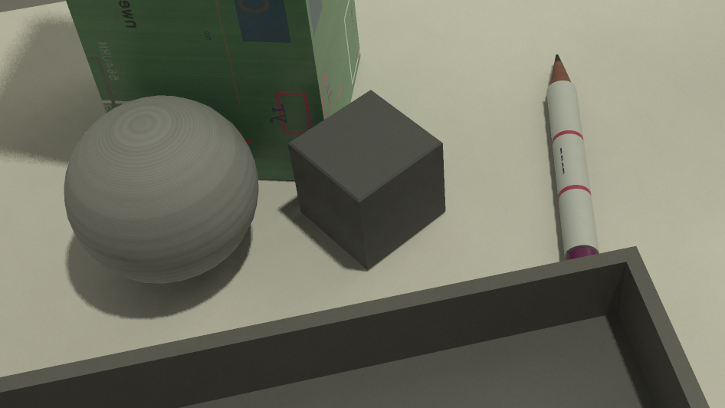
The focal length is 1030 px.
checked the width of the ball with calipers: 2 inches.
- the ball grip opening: 2 inches
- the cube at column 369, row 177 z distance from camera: 11 inches
